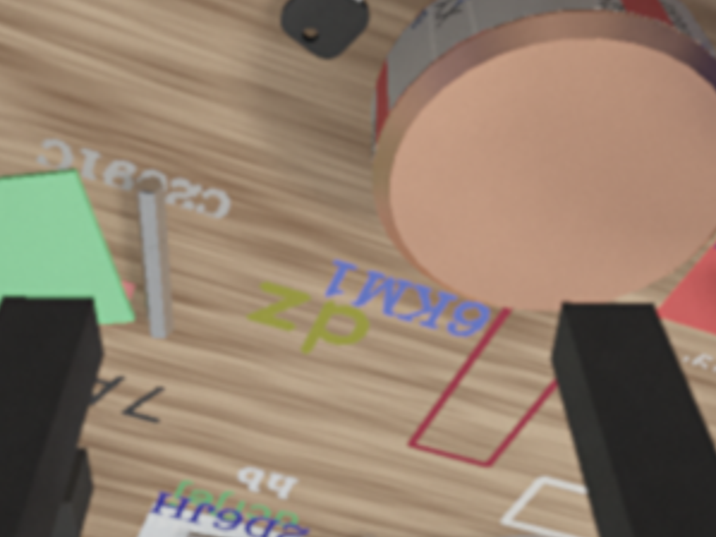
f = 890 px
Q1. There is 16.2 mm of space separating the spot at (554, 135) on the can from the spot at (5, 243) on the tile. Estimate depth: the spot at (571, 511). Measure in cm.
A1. 35.1 cm.

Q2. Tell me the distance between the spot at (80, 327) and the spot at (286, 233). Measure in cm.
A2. 16.1 cm.

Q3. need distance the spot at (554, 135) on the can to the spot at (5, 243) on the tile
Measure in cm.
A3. It looks closer to 16.2 cm, so I'd double-check that 16.2 mm.

